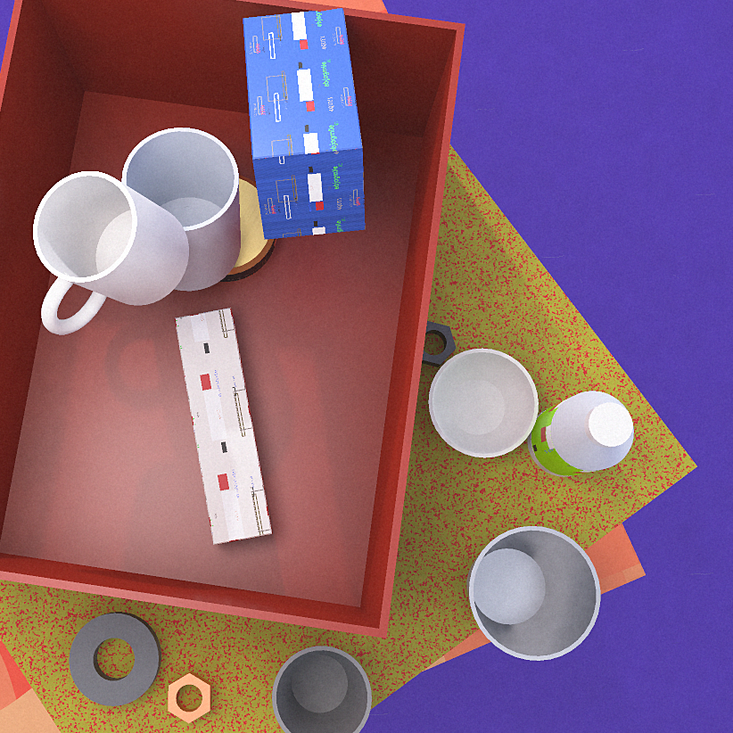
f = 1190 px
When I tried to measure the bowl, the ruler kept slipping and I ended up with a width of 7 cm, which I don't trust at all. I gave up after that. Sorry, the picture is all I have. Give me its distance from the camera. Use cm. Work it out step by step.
Actual size ≈ 8.5 cm
Edges: (429, 403), (538, 403)
Size in pixels = 538 - 429 = 109 px
Distance = focal length * actual size / size in pixels = 1190 * 8.5 / 109 = 92.8 cm
